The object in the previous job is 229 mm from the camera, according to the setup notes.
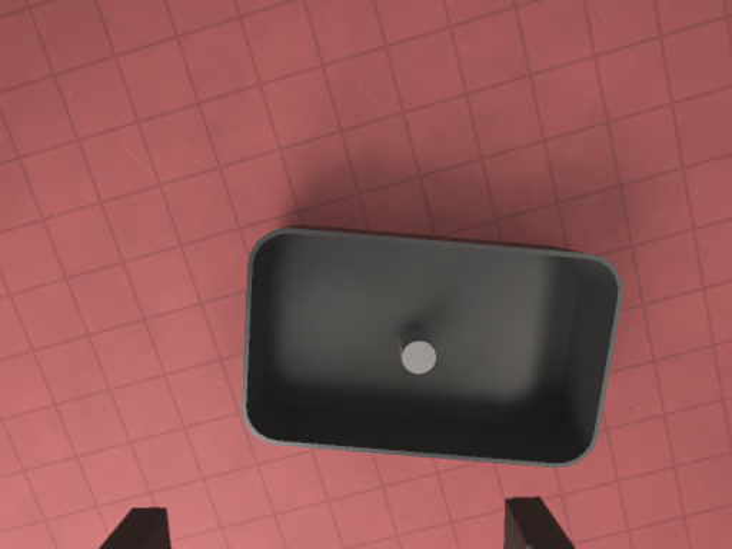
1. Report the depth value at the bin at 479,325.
404 mm
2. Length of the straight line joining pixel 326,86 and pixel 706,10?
319 mm
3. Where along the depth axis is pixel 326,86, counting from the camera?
376 mm
